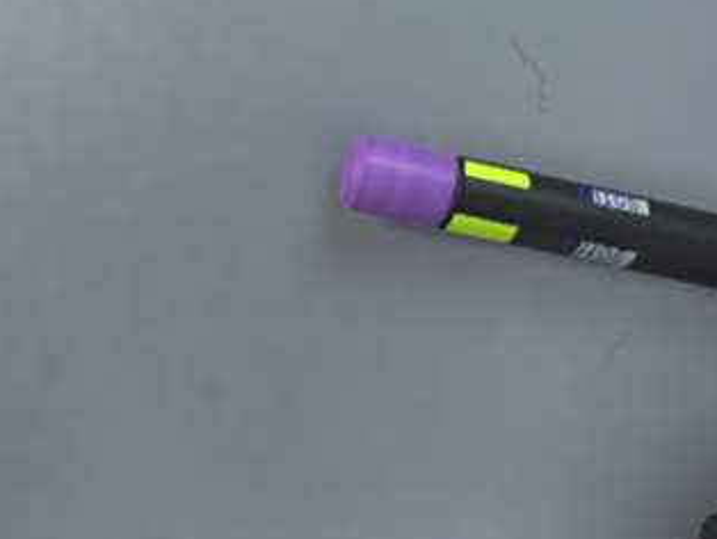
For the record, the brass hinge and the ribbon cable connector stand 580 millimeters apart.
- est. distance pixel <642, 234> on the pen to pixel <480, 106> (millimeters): 22
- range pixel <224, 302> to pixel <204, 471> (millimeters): 22
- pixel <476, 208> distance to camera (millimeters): 104
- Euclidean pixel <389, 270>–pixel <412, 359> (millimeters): 11
